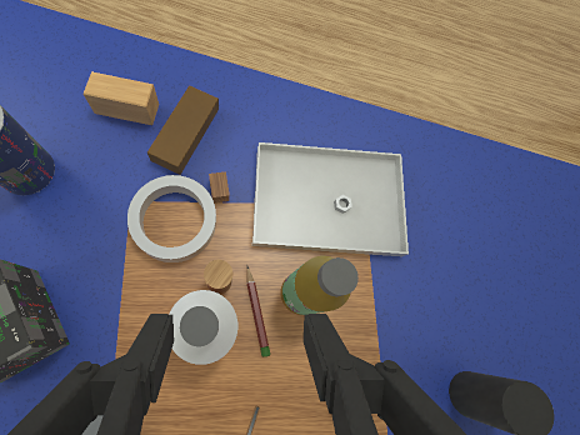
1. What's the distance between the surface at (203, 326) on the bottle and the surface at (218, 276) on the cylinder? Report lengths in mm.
91
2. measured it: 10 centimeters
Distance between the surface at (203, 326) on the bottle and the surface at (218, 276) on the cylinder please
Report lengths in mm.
100
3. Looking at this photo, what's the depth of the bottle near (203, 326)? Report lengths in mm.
306
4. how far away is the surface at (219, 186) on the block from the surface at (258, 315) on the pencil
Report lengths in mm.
176
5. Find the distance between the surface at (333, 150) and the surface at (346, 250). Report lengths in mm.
146
